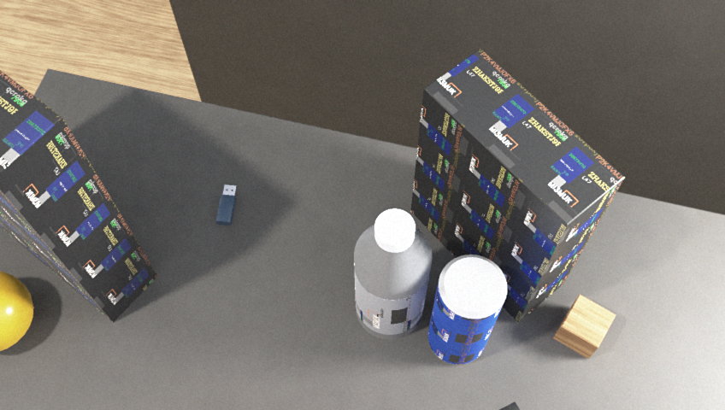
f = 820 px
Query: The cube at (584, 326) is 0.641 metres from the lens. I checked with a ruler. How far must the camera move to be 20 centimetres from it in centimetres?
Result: 44.1 centimetres.
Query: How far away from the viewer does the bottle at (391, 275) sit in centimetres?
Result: 56.5 centimetres.
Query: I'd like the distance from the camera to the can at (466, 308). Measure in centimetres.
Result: 55.6 centimetres.
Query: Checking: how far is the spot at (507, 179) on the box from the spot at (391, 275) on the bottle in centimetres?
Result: 10.2 centimetres.
